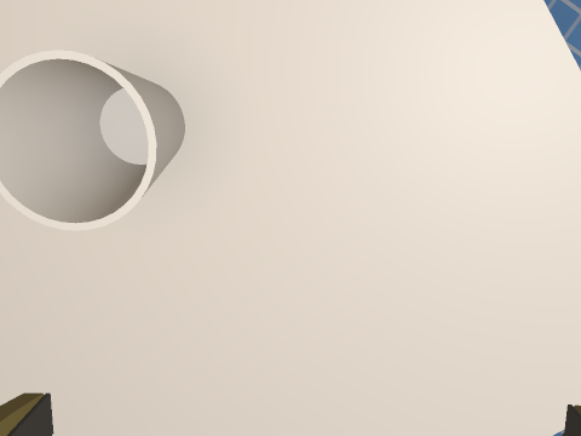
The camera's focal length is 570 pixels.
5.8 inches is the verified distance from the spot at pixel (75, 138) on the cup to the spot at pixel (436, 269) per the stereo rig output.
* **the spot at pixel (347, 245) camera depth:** 9.1 inches.
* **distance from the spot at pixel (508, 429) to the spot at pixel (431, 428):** 1.3 inches.
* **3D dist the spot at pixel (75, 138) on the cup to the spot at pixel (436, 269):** 5.8 inches.
